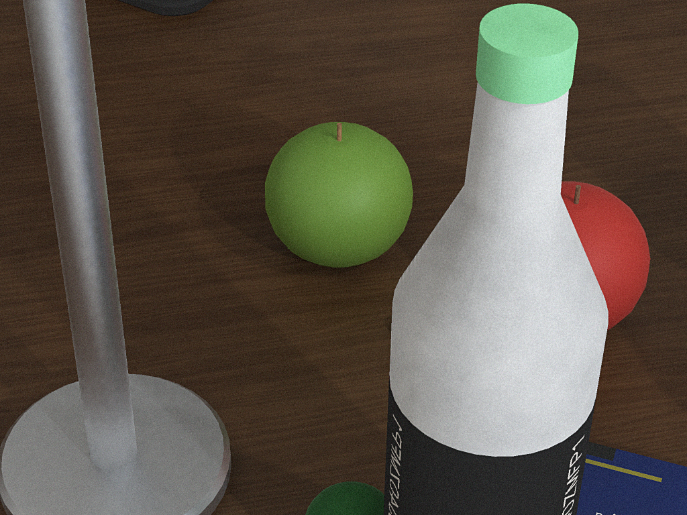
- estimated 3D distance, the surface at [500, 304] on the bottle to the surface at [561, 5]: 579 mm
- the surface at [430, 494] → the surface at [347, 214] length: 255 mm
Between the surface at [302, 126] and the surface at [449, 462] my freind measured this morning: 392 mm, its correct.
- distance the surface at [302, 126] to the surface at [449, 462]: 392 mm
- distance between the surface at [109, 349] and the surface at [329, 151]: 176 mm
